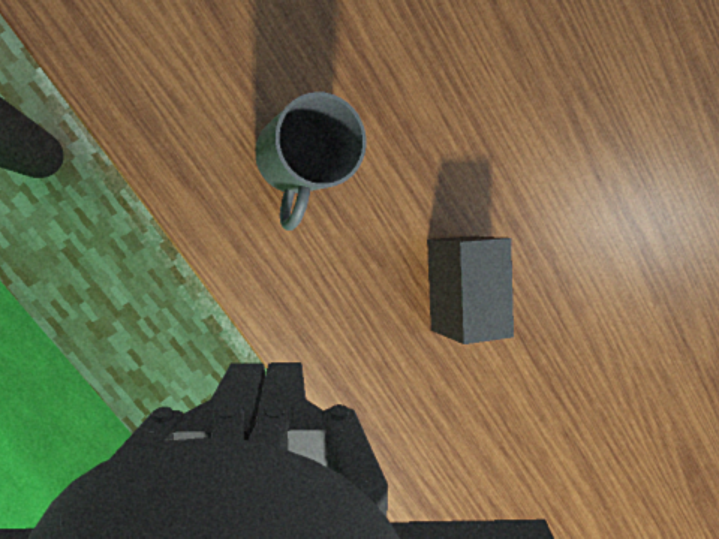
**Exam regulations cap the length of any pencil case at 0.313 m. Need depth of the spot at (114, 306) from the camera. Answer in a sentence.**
The spot at (114, 306) sits 1.119 m from the camera.

